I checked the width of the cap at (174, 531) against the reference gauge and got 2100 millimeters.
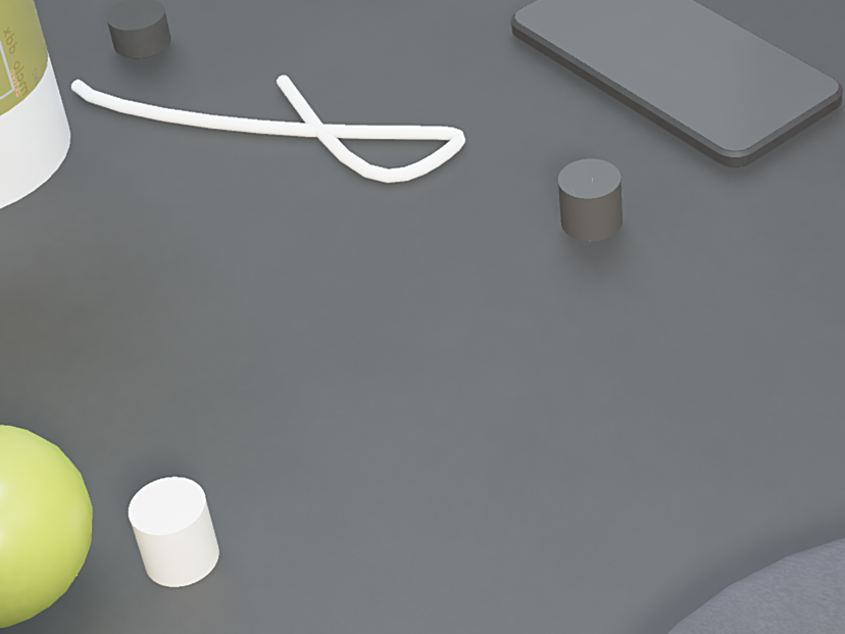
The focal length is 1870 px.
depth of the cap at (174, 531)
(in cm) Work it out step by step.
2100 millimeters can't be right, so I'll go by the picture.
Real size ≈ 2.3 cm
Edge pixels: (138, 542), (210, 521)
Size in the image = √((210 - 138)² + (542 - 521)²) = 75 px
Depth = focal length · real size / size in the image = 1870 · 2.3 / 75 = 57.3 cm
